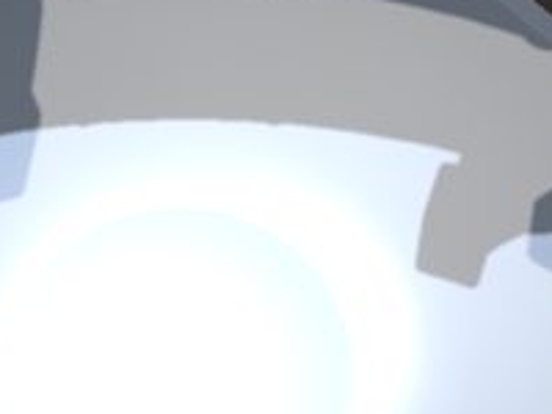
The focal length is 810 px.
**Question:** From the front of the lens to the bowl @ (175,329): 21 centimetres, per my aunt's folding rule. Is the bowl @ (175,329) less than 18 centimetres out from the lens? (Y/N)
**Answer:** N

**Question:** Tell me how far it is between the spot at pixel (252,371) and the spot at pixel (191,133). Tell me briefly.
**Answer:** Straight line: 7 centimetres.

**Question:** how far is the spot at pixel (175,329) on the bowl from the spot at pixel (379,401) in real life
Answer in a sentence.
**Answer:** It comes to 6 centimetres.

